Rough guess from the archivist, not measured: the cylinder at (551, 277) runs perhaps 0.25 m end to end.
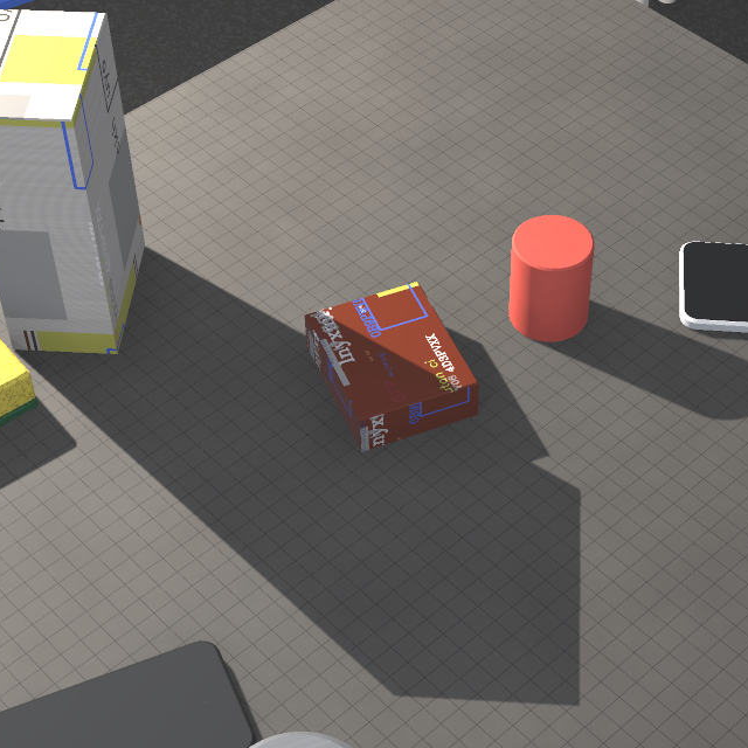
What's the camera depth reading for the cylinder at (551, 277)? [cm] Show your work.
True size ~ 7.2 cm
Edge pixels: (546, 340), (555, 215)
Apparent size = sqrt((555 - 546)**2 + (340 - 215)**2) = 125 px
Focal length ~ 1760 px
Depth = focal length * true size / apparent size = 1760 * 7.2 / 125 = 101.4 cm
